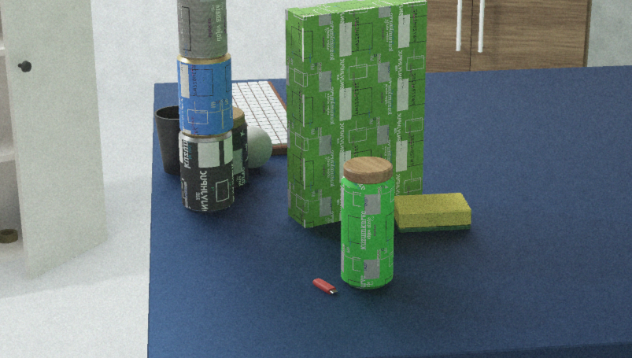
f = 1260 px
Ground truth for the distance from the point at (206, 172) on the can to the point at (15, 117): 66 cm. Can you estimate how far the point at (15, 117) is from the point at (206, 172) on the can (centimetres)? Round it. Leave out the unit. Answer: 66
